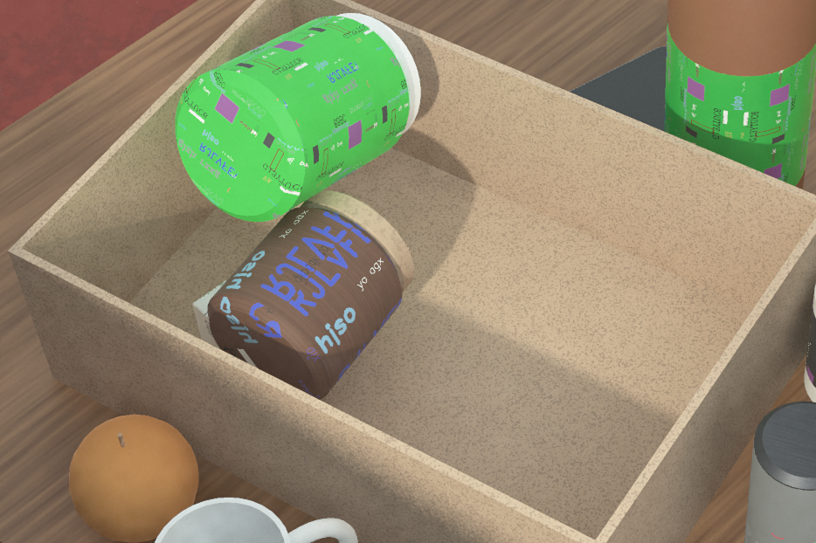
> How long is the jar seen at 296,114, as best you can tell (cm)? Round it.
15 cm.
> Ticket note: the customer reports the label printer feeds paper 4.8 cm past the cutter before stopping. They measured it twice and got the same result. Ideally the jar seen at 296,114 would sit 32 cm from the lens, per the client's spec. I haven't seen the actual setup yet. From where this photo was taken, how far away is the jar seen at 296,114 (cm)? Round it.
111 cm.
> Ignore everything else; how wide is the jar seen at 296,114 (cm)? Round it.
9 cm.
